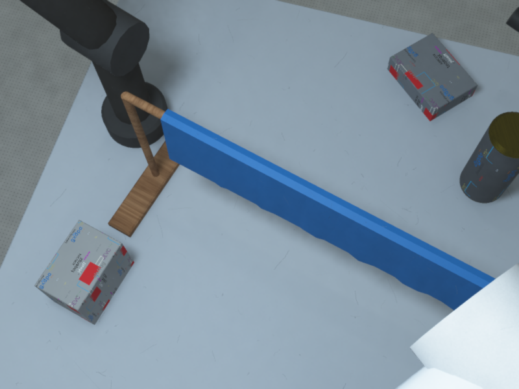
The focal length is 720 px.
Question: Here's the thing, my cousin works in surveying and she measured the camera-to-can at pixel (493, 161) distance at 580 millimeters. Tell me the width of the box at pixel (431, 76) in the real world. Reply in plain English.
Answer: Width-wise, the box at pixel (431, 76) comes in at 73 millimeters.

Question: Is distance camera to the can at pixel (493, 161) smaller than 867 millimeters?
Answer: Yes.

